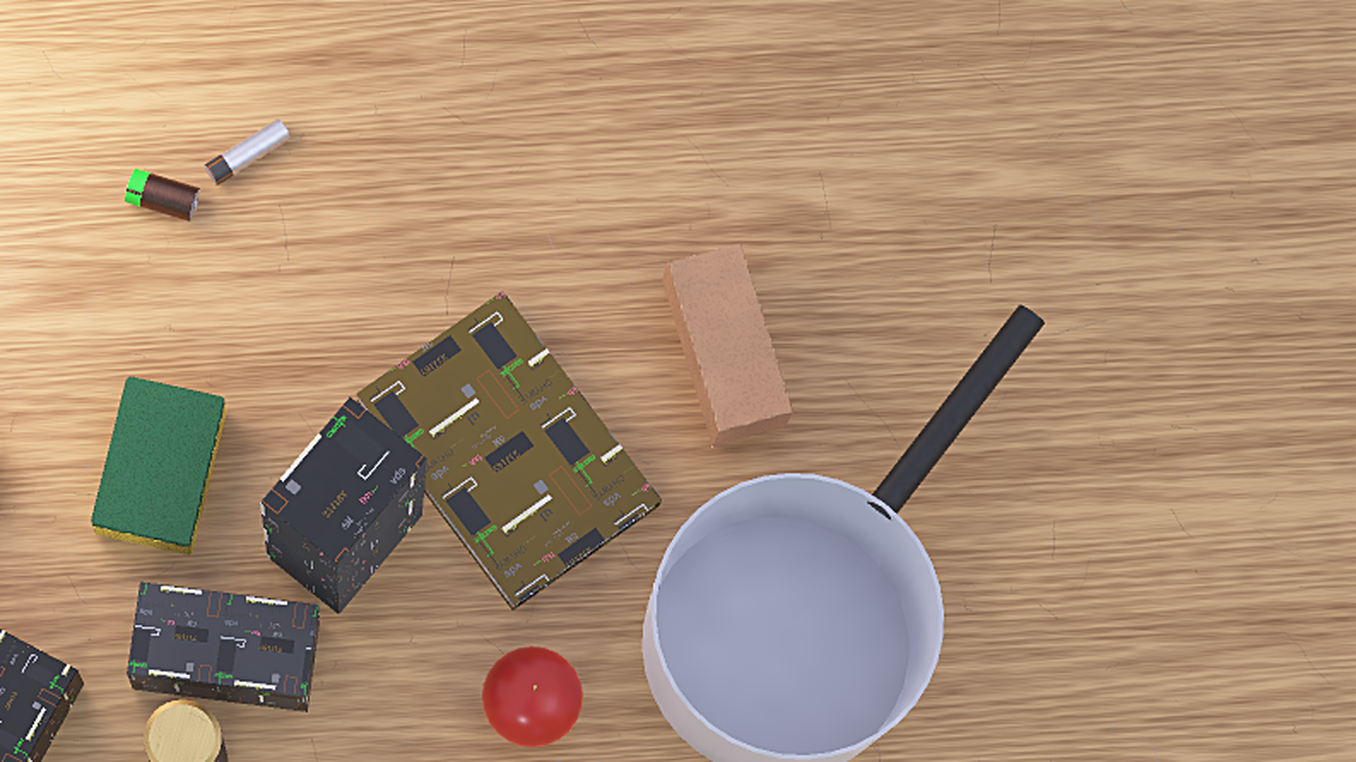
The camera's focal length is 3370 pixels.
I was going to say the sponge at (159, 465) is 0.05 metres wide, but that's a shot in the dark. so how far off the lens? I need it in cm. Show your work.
Physical size ≈ 7.4 cm
Opposite edges: (109, 453), (208, 477)
Apparent size = sqrt((208 - 109)^2 + (477 - 453)^2) = 102 px
Depth = focal length * physical size / apparent size = 3370 * 7.4 / 102 = 244.5 cm
